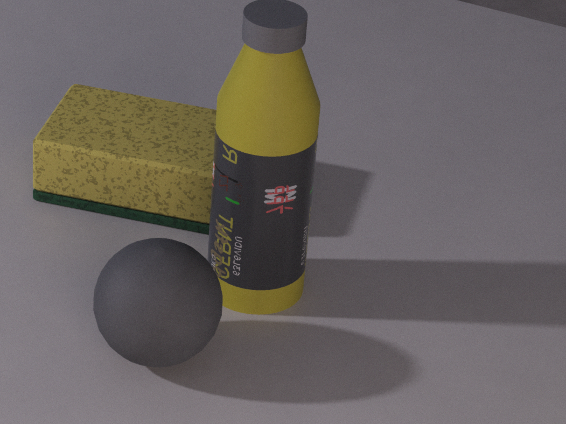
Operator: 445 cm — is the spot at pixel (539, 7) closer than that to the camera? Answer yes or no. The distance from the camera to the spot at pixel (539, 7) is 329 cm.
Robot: Yes
